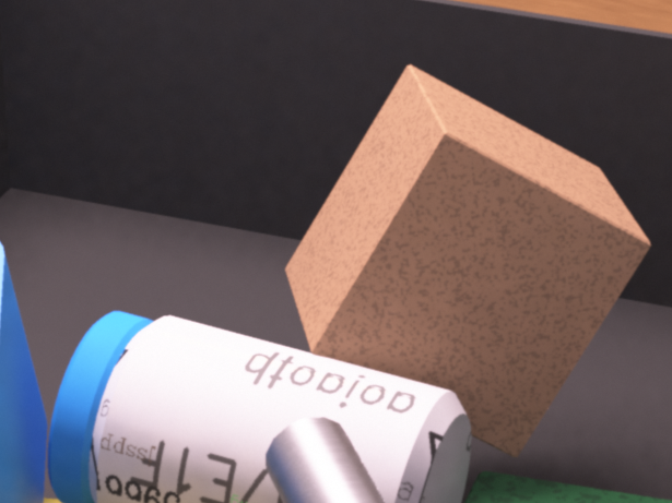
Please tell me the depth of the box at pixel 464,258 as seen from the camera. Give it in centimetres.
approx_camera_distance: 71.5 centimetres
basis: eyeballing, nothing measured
Its depth is about 99.5 centimetres.
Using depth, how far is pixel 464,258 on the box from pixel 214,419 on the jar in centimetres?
It's about 9.9 centimetres.
